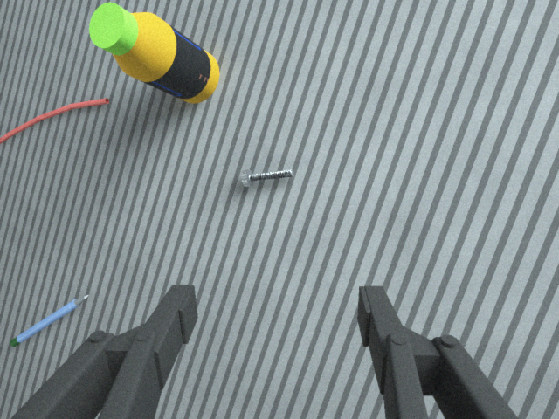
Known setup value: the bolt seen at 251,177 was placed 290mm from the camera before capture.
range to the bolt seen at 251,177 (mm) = 290
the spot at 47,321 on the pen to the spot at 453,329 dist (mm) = 346
